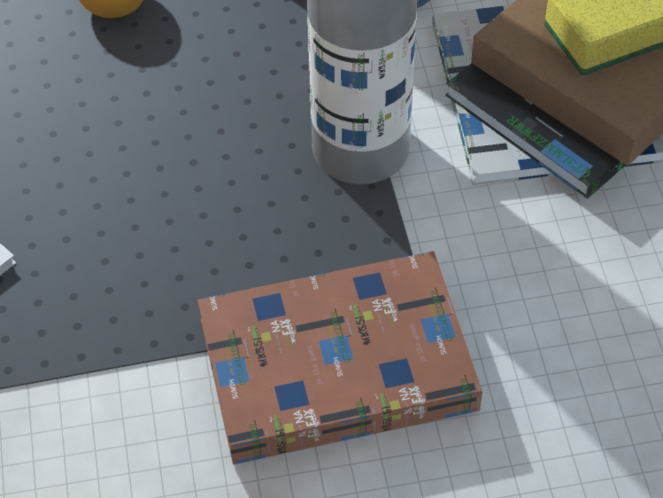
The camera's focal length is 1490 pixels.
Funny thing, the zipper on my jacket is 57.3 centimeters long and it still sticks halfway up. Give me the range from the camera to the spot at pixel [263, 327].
Estimated at 102.9 centimeters.
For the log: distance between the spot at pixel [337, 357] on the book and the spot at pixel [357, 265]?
Around 9.8 centimeters.
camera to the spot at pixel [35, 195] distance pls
Estimated at 112.9 centimeters.
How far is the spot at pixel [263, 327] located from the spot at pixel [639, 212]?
~30.2 centimeters
